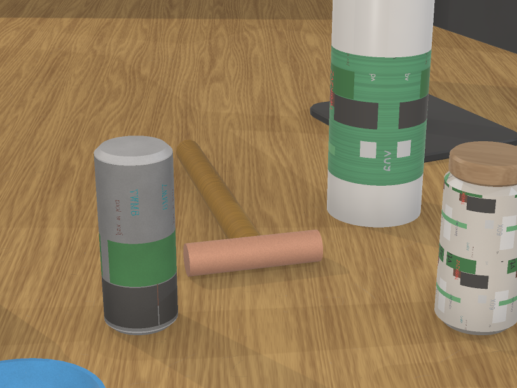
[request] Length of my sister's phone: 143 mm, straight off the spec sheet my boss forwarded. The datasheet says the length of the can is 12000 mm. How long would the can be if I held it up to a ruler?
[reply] I think there's been a mix-up: it looks like 140 mm, not 12000 mm.
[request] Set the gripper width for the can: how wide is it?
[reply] Around 51 mm, I'd say.
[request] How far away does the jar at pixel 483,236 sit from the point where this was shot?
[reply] I'd say 716 mm.
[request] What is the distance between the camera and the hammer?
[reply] Maybe 861 mm.
